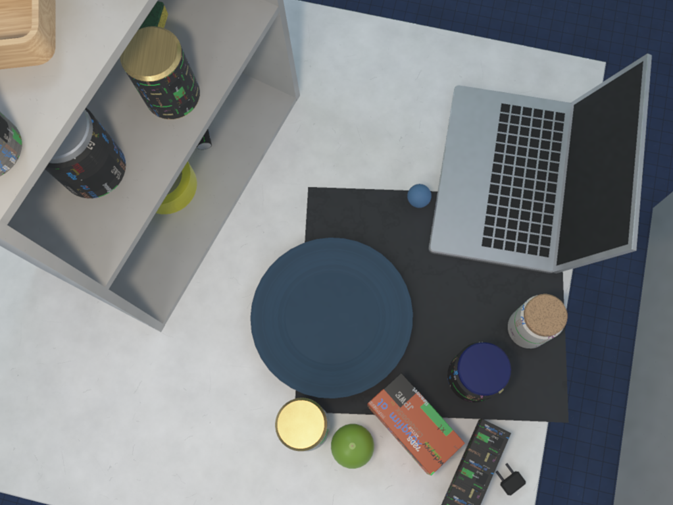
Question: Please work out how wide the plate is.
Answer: I'd put it at 259 mm.

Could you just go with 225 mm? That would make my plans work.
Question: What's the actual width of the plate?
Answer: Something like 259 mm.

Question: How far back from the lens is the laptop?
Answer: The depth is 1207 mm.

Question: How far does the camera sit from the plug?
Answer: 1076 mm or so.

